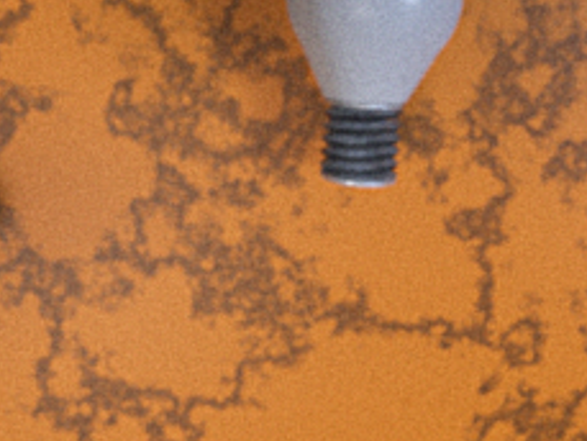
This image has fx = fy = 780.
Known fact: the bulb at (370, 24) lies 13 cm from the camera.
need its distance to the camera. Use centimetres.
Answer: 13
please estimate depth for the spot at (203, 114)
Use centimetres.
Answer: 16.6
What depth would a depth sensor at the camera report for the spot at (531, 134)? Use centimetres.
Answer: 16.7
